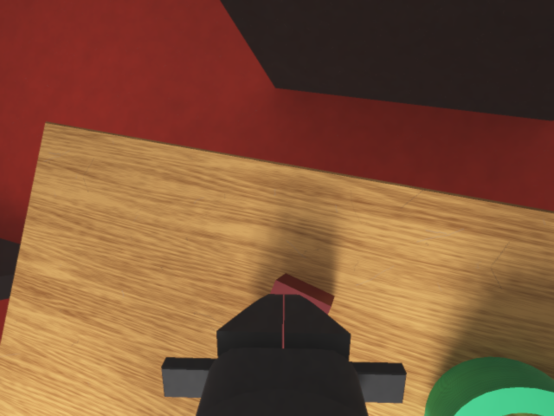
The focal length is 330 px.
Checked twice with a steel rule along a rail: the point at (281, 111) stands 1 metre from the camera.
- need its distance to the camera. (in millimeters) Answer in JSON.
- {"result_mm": 1000}
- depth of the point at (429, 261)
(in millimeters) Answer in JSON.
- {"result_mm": 239}
